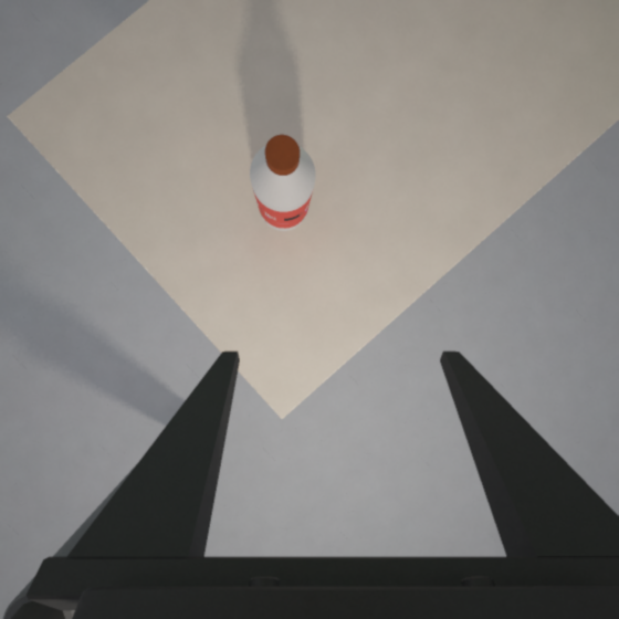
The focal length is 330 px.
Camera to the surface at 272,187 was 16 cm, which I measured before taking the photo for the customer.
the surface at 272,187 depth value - 16 cm
